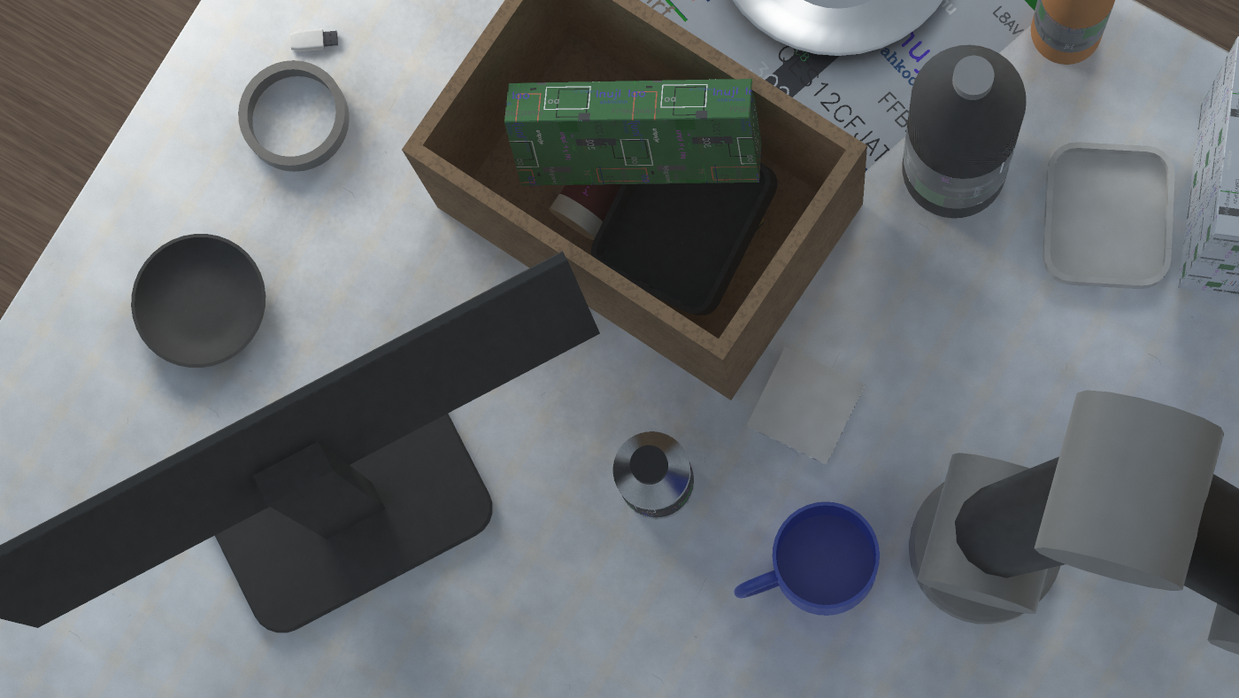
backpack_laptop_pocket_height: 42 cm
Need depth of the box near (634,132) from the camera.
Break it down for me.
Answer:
Real size: about 19.6 cm
Opposite edges: (508, 135), (759, 130)
Apparent size = sqrt((759 - 508)^2 + (135 - 130)^2) = 251 px
Focal length: about 2950 px
Depth = focal length * real size / apparent size = 2950 * 19.6 / 251 = 230.4 cm
